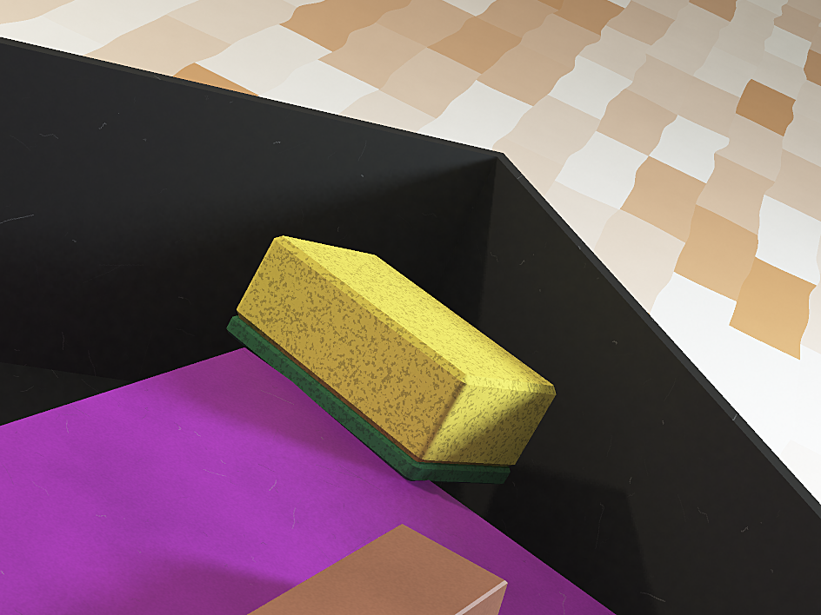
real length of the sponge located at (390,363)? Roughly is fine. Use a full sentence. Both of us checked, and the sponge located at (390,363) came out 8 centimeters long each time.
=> Along its longest axis, the sponge located at (390,363) measures 8 centimeters.
